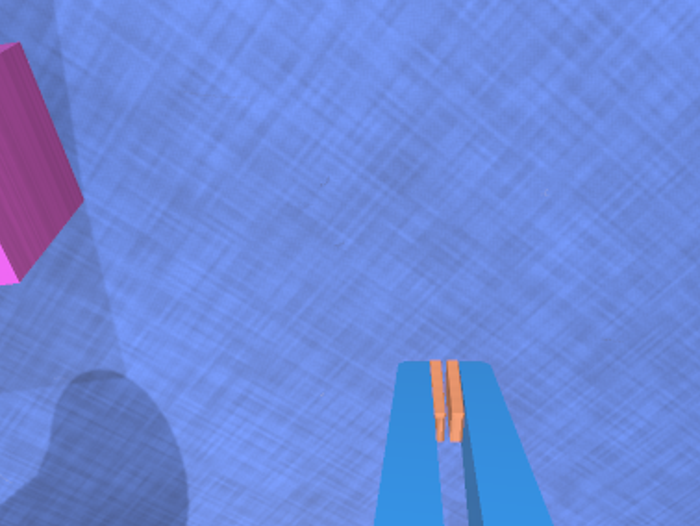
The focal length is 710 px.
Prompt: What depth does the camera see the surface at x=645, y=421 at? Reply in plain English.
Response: It's 23.9 centimetres away.

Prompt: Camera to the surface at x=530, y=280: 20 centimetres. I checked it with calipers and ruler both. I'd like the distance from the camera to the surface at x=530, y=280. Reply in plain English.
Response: From what you told me, 20 centimetres.

